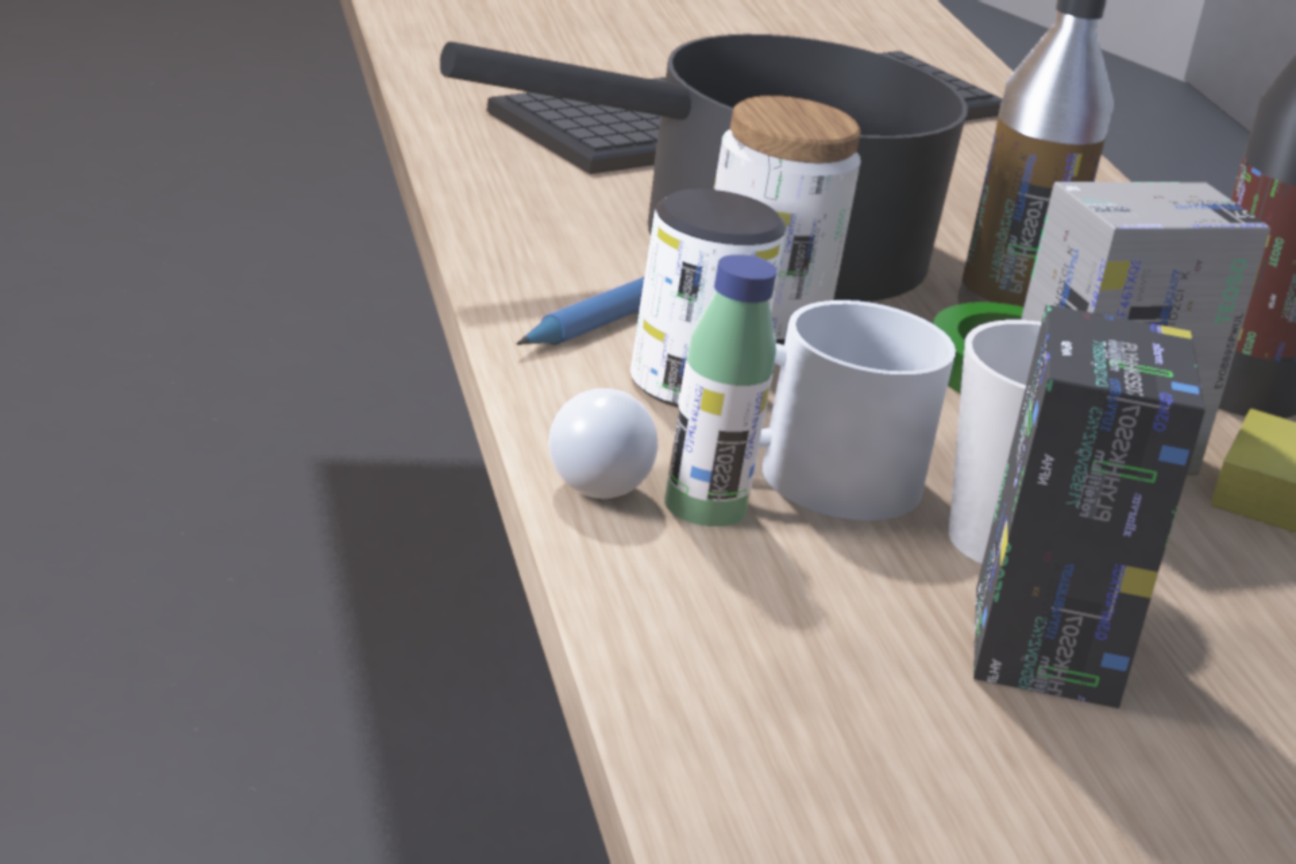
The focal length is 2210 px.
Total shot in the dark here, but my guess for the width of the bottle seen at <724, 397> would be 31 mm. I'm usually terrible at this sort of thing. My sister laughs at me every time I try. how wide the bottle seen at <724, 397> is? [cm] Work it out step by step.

Depth ≈ 111.6 cm
Endpoints: (684, 383), (767, 397)
Span in pixels = √((767 − 684)² + (397 − 383)²) = 84 px
Physical span = depth × span in pixels / focal length = 111.6 × 84 / 2210 = 4.2 cm
